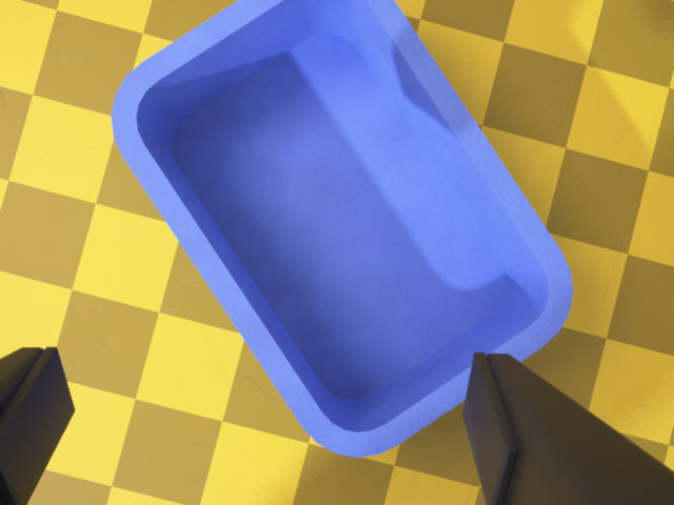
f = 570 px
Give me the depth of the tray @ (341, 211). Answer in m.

approximately 0.204 meters

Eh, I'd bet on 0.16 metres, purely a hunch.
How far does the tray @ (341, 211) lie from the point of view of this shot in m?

approximately 0.204 meters

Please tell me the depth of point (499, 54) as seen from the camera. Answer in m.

approximately 0.21 meters

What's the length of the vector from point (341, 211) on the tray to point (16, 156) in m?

approximately 0.119 meters

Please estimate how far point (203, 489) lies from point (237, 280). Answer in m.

approximately 0.086 meters

